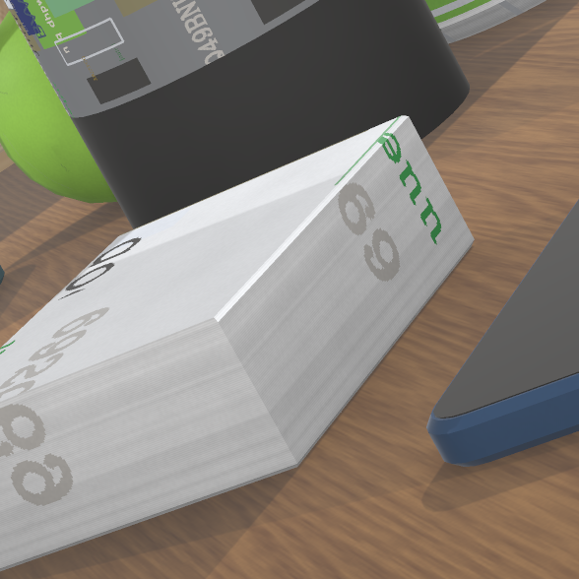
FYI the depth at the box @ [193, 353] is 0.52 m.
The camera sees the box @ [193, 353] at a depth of 0.52 m.
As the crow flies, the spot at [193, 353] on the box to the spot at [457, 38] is 0.351 m.
